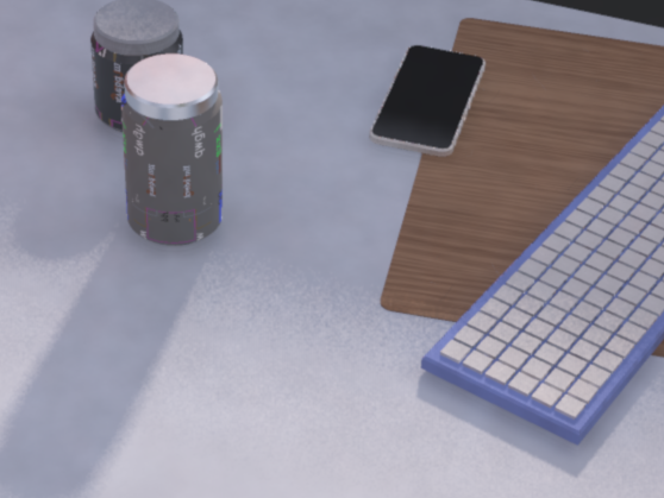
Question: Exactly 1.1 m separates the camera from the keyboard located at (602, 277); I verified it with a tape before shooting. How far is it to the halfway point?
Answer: It works out to 0.55 m.

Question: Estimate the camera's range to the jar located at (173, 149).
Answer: That's 1.07 m.

